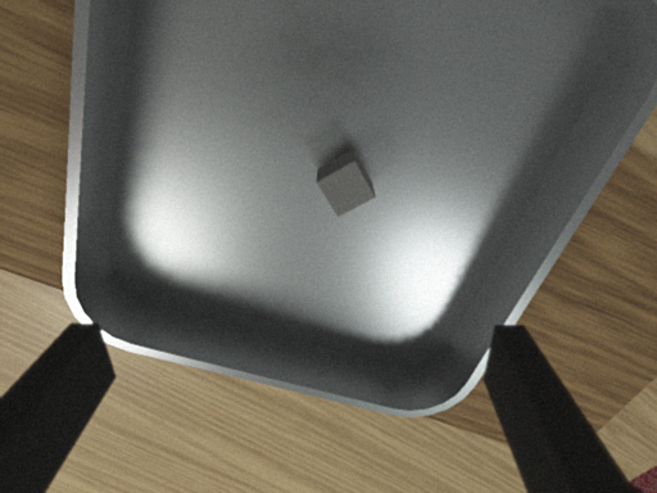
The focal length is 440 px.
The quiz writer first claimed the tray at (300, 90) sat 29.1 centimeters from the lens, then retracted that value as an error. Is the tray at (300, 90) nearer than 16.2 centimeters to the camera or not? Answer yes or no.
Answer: No
